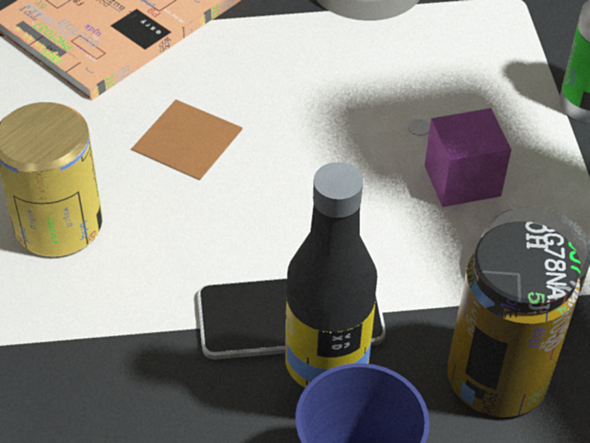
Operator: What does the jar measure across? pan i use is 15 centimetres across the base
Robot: Something like 7.3 centimetres.
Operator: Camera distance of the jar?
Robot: Roughly 80.8 centimetres.
